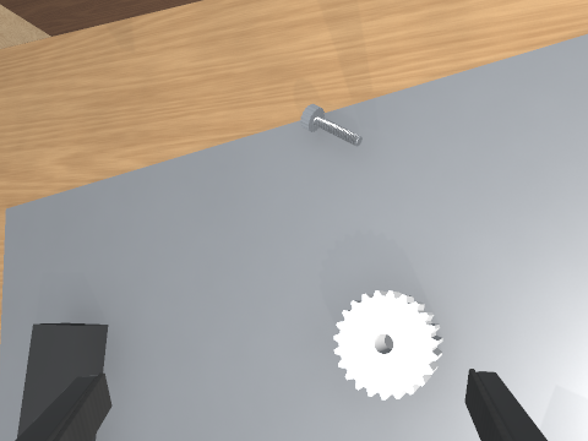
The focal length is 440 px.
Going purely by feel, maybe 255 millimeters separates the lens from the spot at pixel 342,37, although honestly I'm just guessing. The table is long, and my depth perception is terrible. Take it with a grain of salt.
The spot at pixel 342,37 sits 260 millimeters from the camera.
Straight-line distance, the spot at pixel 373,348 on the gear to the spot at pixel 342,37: 177 millimeters.
